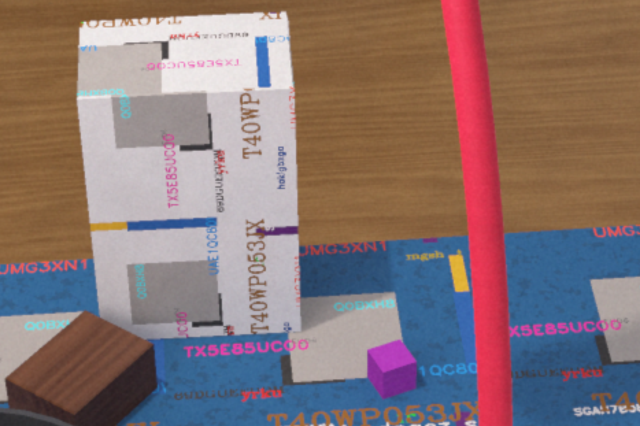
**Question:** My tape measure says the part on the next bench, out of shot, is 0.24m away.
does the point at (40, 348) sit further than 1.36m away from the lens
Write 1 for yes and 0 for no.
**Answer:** 0

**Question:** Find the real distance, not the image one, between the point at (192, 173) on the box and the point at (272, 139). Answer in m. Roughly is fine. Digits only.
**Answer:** 0.04

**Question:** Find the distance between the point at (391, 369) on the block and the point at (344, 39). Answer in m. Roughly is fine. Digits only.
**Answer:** 1.38

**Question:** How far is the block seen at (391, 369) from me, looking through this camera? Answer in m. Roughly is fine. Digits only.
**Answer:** 1.12

